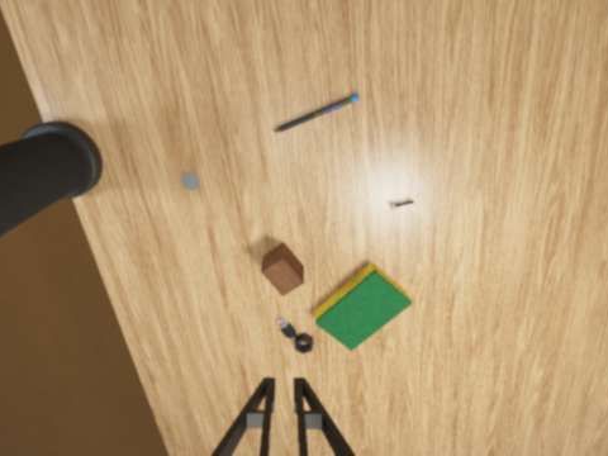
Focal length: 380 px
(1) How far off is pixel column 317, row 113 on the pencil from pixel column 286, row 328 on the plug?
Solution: Roughly 11.7in.
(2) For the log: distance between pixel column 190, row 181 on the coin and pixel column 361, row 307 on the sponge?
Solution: Roughly 10.7in.
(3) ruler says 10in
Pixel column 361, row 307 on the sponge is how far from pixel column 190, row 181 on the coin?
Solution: 10in.
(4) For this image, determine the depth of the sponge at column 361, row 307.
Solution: Roughly 18.5in.
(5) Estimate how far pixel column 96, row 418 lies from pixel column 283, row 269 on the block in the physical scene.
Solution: Roughly 75.3in.
